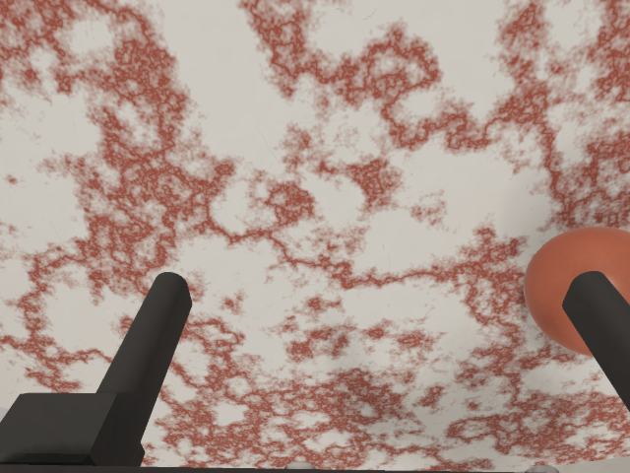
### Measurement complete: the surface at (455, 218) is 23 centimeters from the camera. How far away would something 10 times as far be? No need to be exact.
230 centimeters

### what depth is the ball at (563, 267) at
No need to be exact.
20 centimeters

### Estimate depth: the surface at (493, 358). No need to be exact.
29 centimeters

